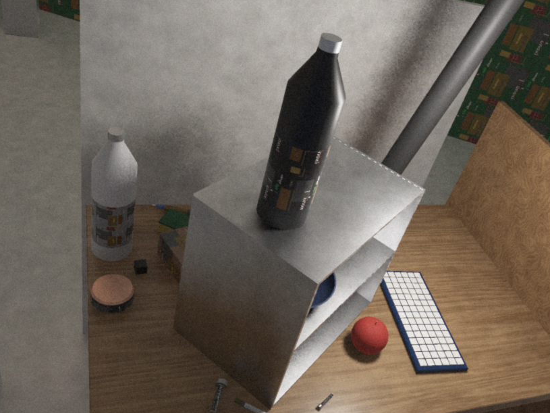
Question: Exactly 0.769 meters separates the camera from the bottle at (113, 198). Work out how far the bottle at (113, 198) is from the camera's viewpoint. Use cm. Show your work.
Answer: Distance from the camera ≈ 76.9 cm, as given
There's nothing to calculate: the depth is 76.9 cm.
